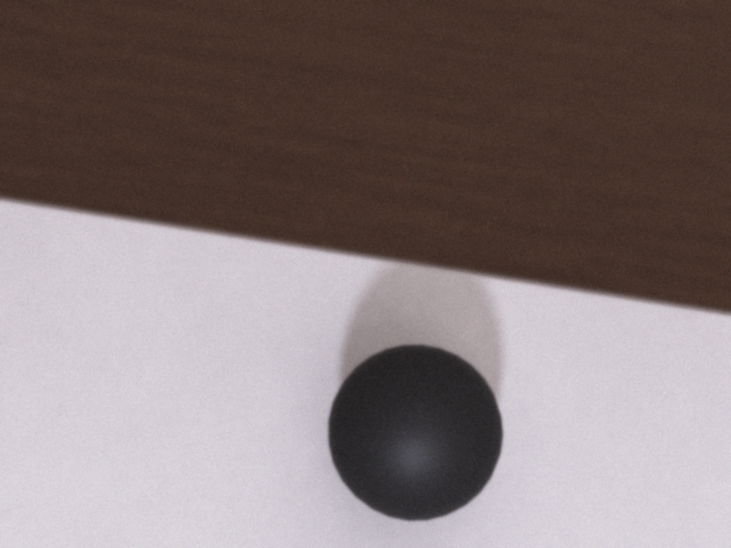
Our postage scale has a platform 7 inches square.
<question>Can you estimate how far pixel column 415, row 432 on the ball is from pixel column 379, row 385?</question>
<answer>0.5 inches</answer>
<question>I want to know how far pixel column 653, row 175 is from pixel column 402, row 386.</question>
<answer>38.1 inches</answer>
